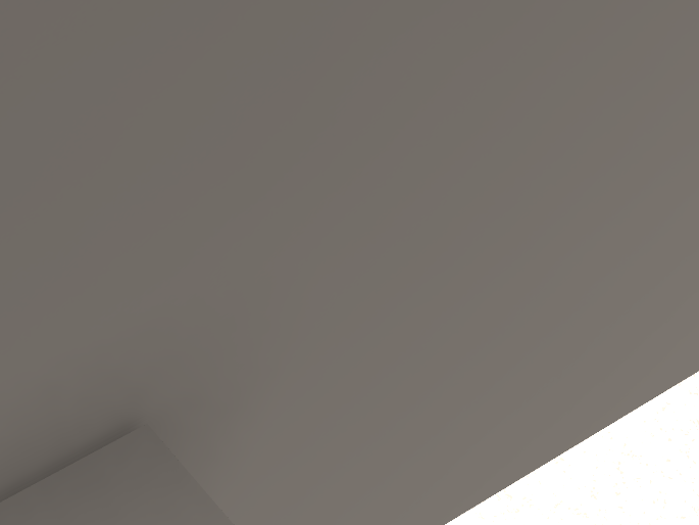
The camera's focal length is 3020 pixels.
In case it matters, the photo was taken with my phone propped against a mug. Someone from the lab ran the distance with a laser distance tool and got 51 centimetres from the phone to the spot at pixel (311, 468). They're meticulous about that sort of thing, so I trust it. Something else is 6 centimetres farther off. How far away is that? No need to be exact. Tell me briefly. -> Going by the figure you gave, it's 57 centimetres.
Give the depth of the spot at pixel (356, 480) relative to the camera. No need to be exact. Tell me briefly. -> The camera is 53 centimetres from the spot at pixel (356, 480).
